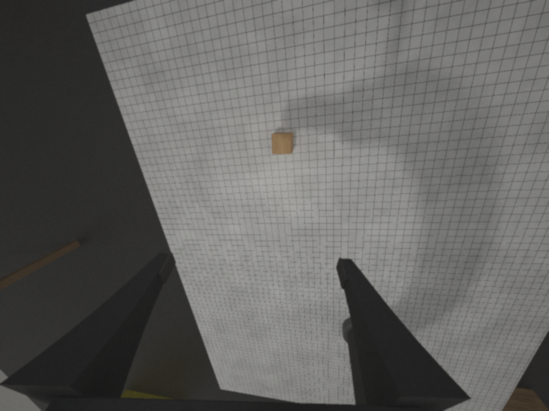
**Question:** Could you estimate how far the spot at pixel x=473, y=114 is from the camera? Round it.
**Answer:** ~0.27 m

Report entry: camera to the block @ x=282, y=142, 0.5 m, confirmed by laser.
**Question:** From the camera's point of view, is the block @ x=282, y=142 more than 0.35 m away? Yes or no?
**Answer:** Yes

